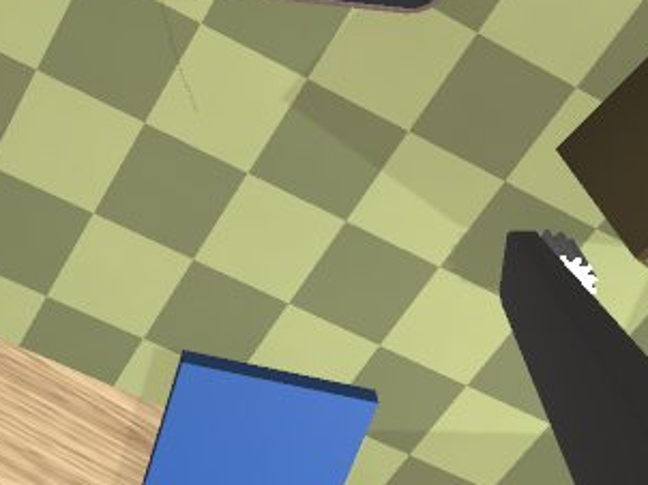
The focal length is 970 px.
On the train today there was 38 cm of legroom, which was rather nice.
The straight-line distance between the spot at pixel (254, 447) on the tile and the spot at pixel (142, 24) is 15.3 cm.
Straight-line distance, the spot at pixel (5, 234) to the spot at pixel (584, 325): 20.9 cm.
